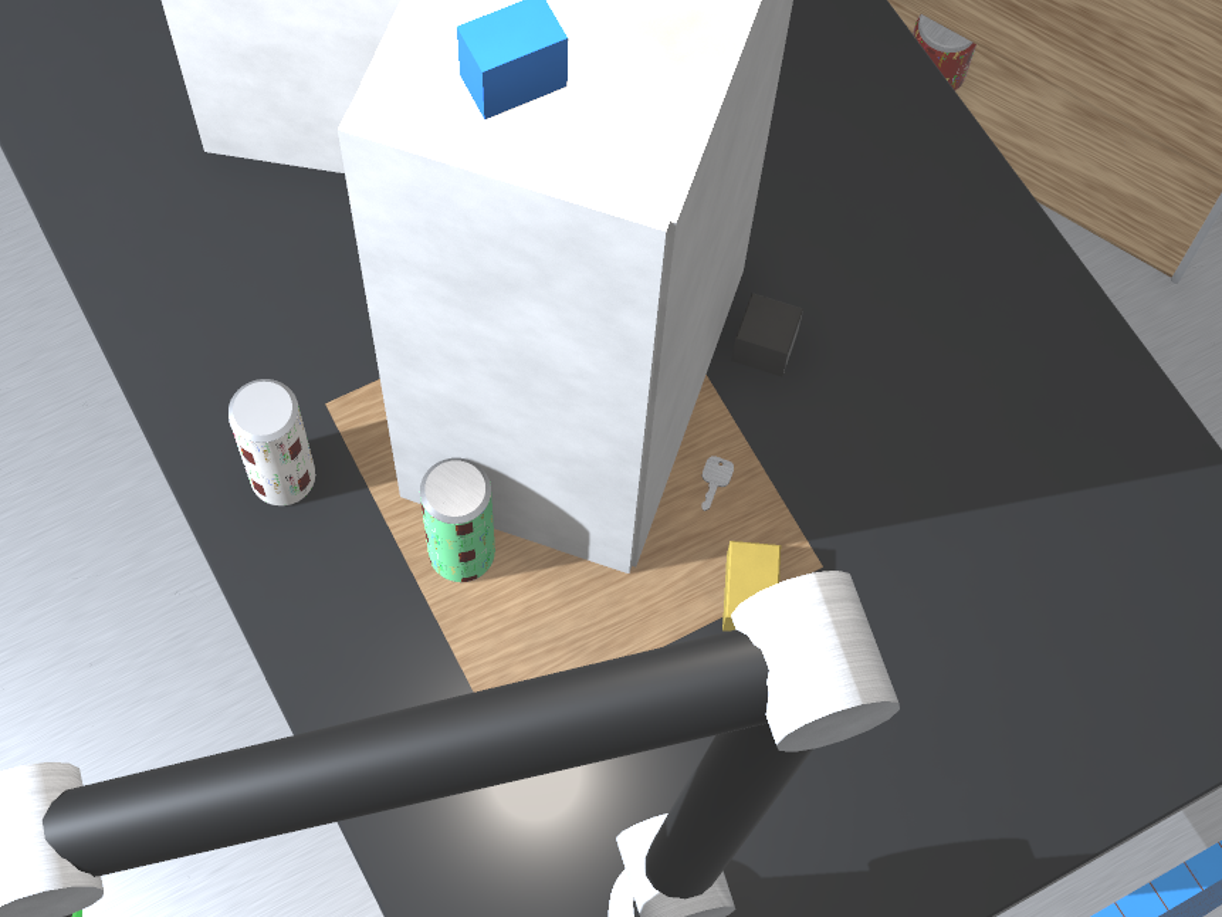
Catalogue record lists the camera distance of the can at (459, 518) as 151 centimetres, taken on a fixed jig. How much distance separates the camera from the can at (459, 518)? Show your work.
Depth = 151.0 cm (as stated)
Answer: 151.0 cm
